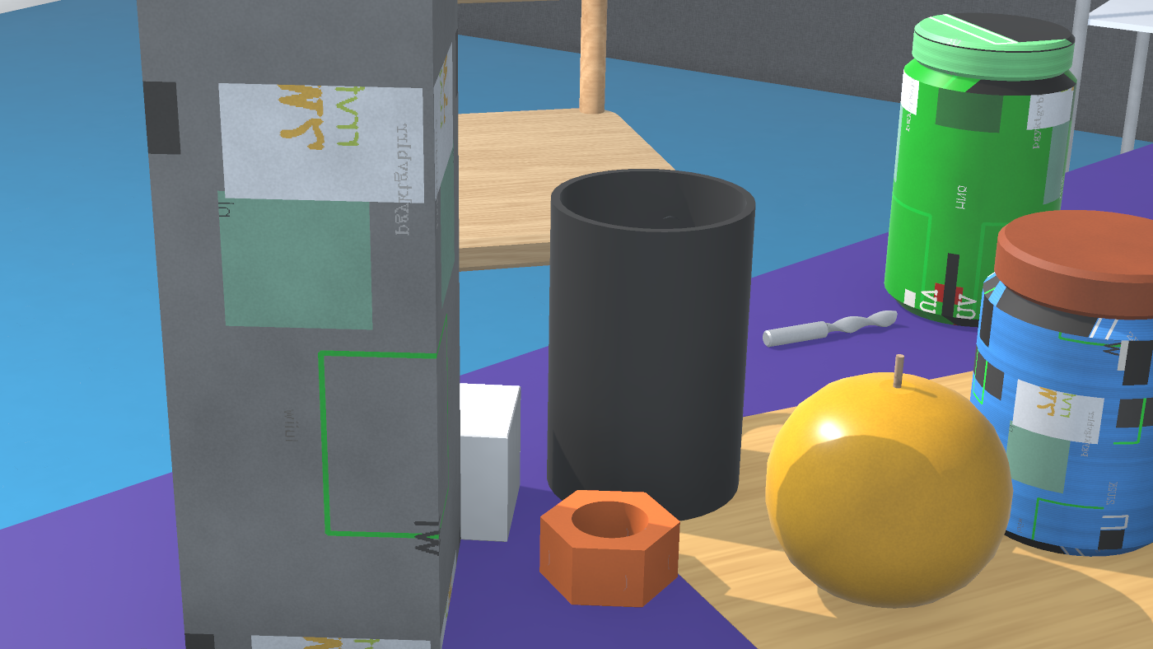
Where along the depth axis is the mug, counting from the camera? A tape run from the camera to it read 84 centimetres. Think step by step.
Distance from the camera ≈ 84.0 cm (from the question)
No estimate is needed, so the answer is 84.0 cm.
